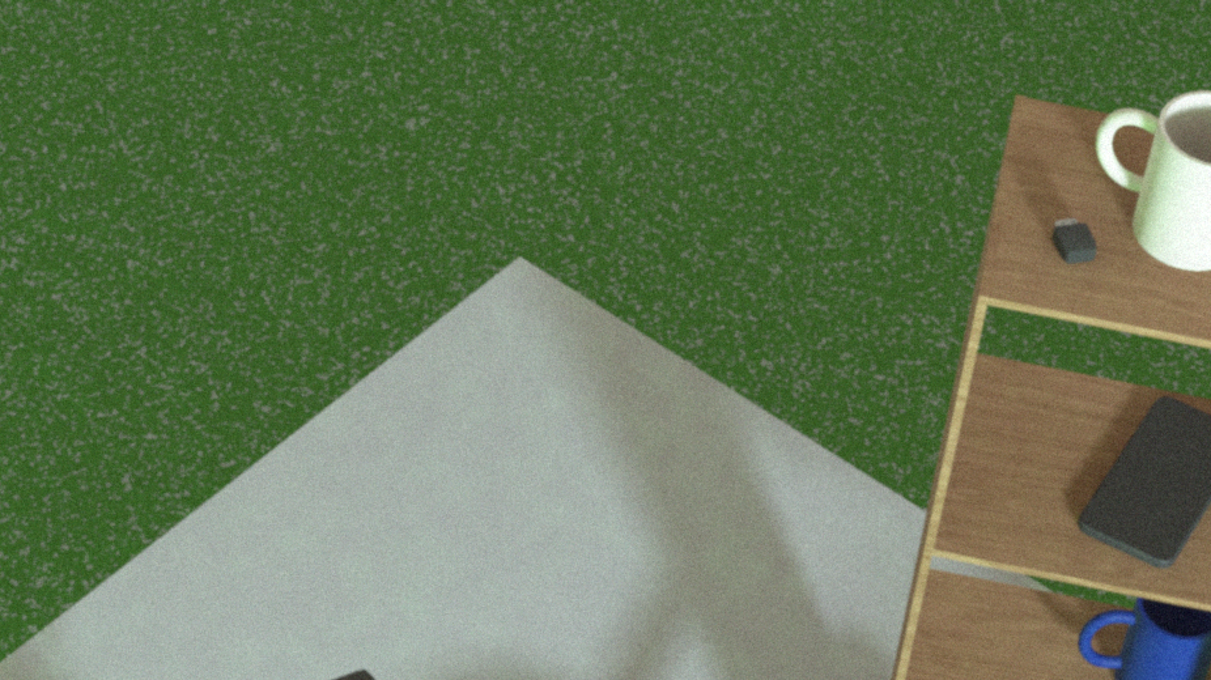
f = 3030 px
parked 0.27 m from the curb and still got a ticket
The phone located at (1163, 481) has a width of 0.07 m.
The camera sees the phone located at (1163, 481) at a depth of 2.09 m.
